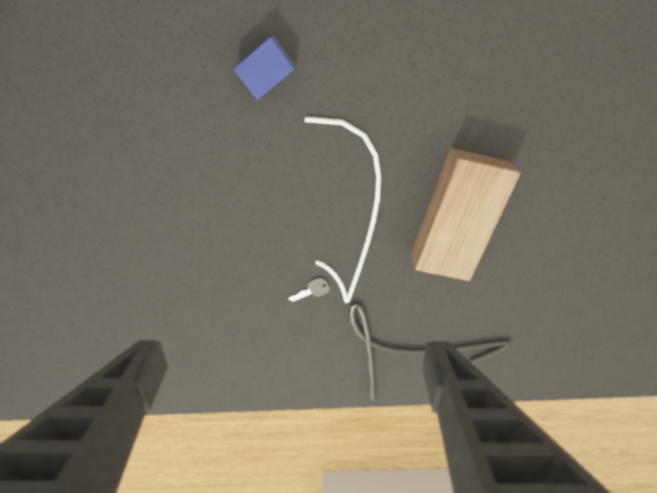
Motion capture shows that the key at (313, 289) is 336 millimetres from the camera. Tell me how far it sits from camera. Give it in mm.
Depth: 336 millimetres.

